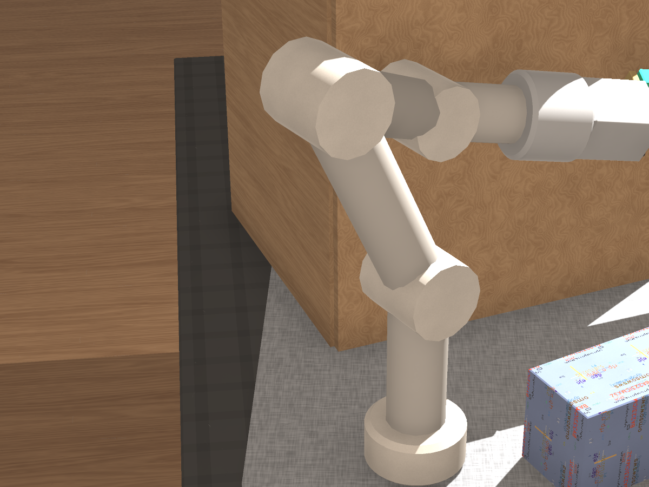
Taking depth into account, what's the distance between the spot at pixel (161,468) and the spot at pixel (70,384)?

roughly 28.7 cm

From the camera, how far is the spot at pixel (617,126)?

roughly 98 cm

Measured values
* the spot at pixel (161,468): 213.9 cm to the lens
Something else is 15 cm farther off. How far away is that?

228.9 cm

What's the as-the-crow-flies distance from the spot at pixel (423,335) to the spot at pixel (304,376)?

roughly 20.1 cm

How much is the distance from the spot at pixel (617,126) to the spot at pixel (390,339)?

roughly 22.9 cm

